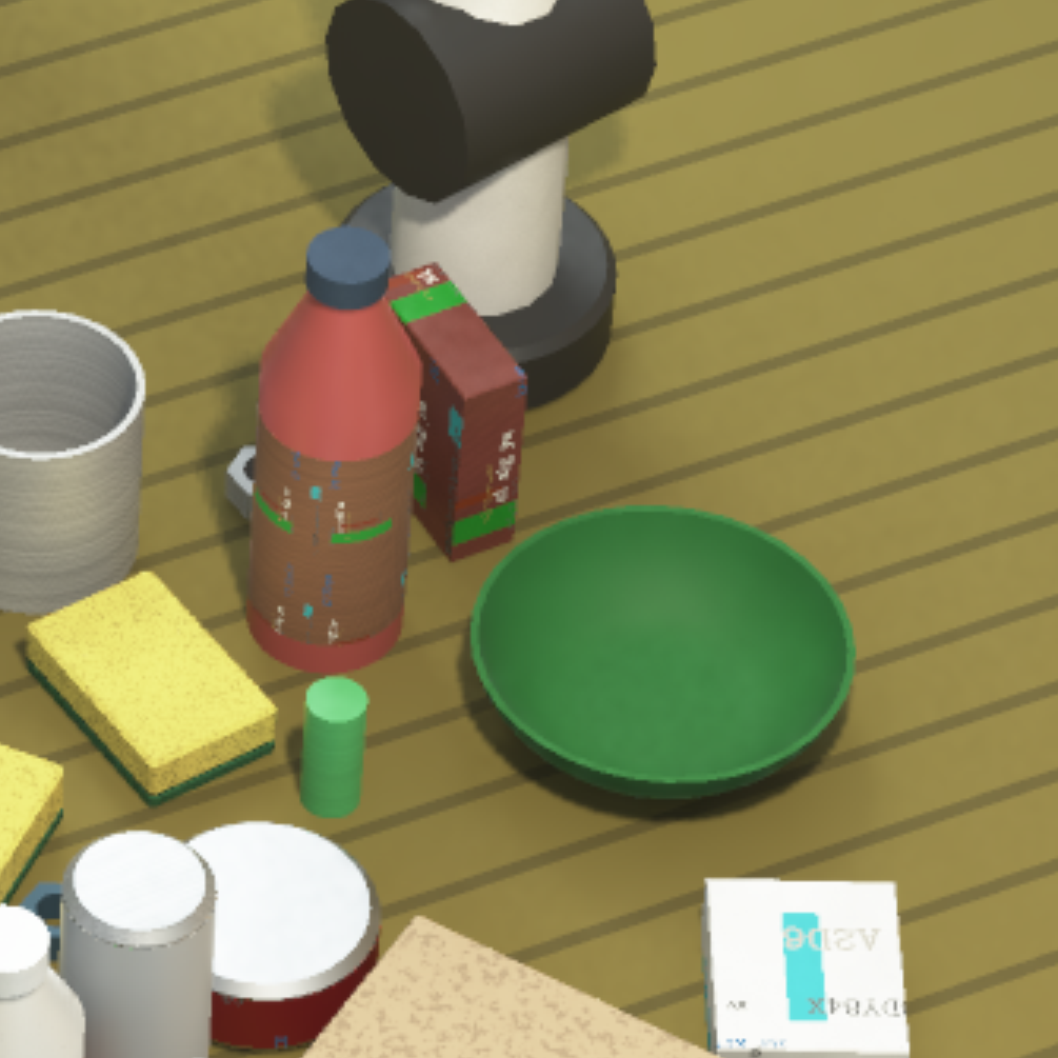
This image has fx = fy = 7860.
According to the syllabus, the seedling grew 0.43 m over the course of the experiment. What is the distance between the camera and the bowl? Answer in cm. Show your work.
True size ≈ 13.9 cm
Edges: (475, 652), (854, 652)
Size in the image = 854 − 475 = 379 px
Depth = focal length × true size / size in the image = 7860 × 13.9 / 379 = 288.3 cm
